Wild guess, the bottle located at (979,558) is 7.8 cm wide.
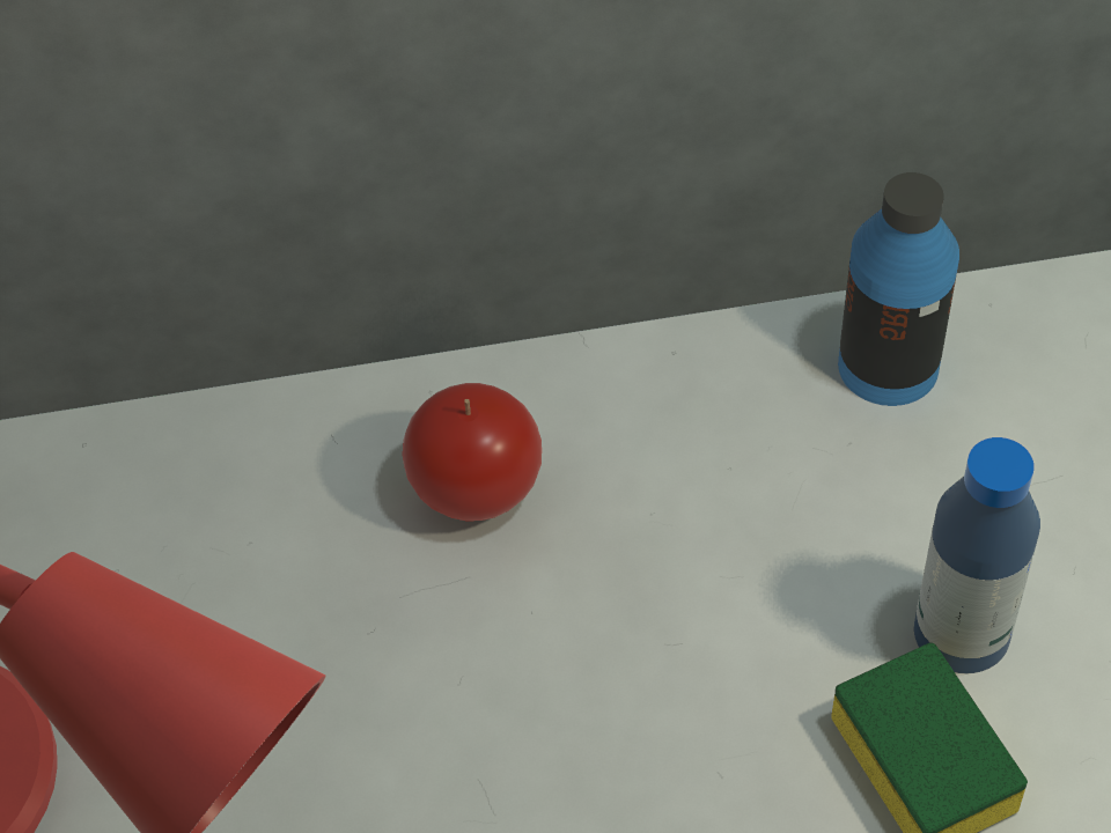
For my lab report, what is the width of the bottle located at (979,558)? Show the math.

Depth: about 97.7 cm
Endpoints: (929, 542), (1029, 567)
Size in the image = sqrt((1029 - 929)^2 + (567 - 542)^2) = 103 px
Focal length: about 2100 px
Real size = depth * size in the image / focal length = 97.7 * 103 / 2100 = 4.8 cm
